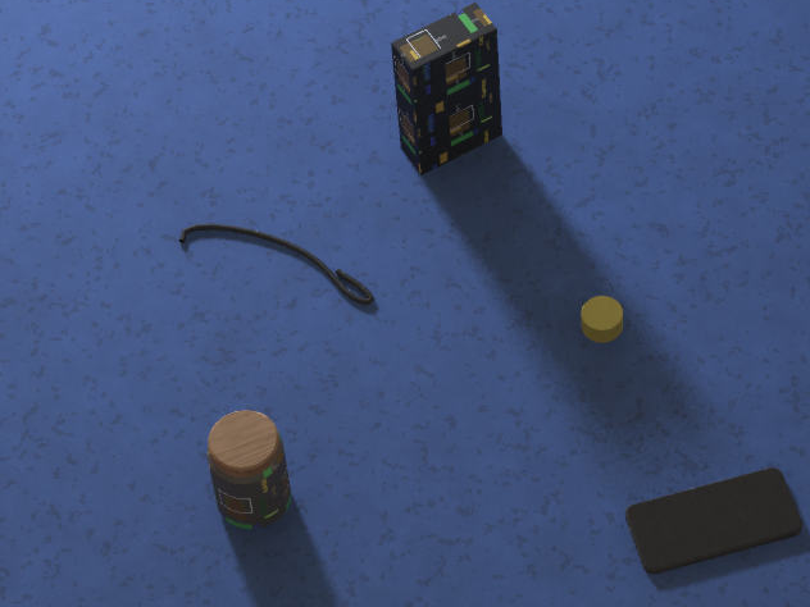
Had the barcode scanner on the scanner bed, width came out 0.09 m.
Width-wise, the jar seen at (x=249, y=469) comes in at 0.06 m.
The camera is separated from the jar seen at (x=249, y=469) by 2.78 m.
